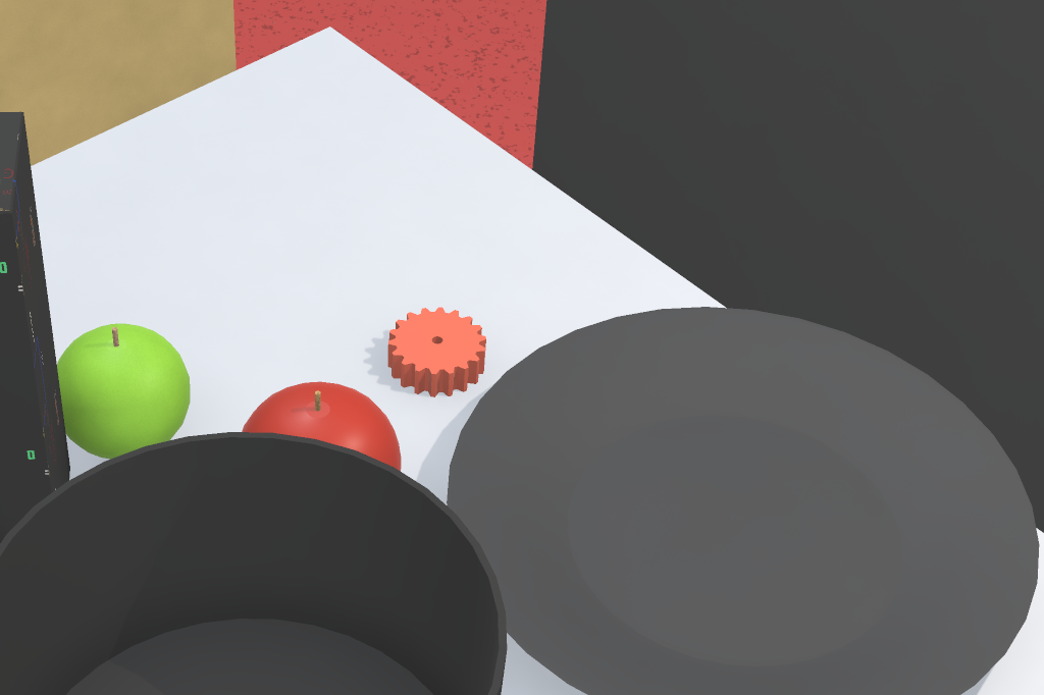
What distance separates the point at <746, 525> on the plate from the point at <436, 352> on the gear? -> about 17.4 centimetres
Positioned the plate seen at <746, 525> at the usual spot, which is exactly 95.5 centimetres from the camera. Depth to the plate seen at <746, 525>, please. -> 95.5 centimetres
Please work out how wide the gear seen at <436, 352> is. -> about 4.7 centimetres
